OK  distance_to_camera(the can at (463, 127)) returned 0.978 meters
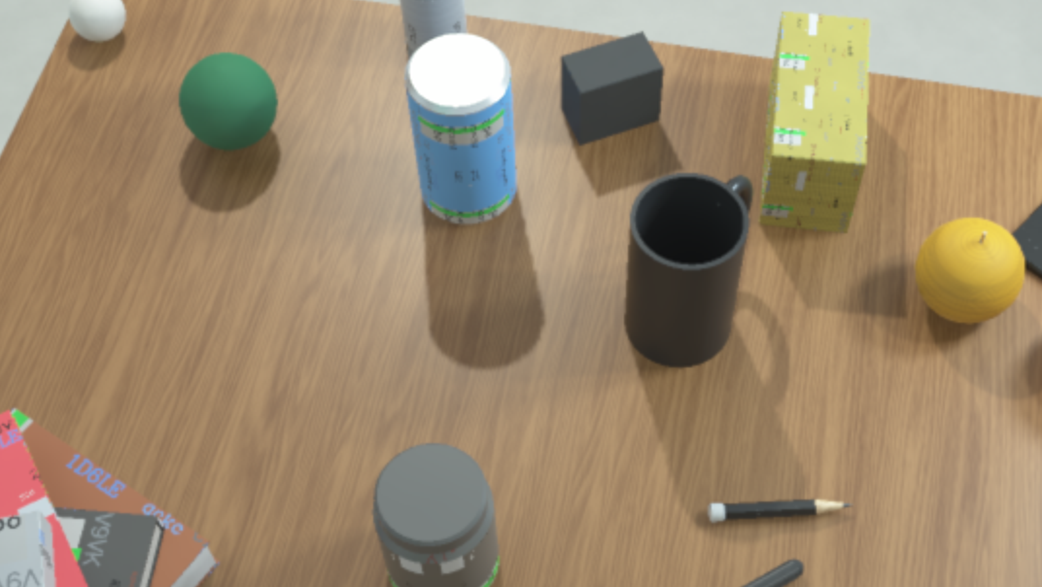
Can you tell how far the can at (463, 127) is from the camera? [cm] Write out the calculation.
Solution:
Distance ≈ 97.8 cm (from the question)
So the depth is 97.8 cm.
